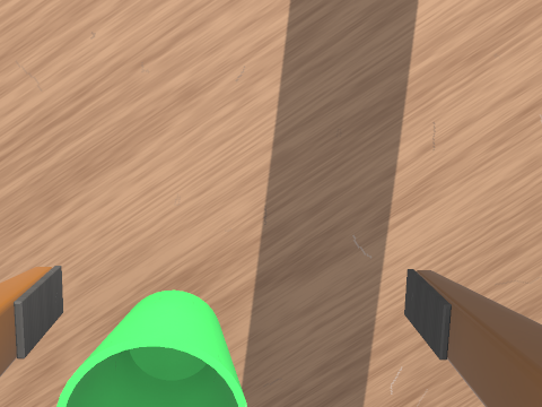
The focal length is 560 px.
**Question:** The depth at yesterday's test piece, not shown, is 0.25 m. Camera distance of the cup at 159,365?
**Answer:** The cup at 159,365 has a depth from the camera of 0.267 m.

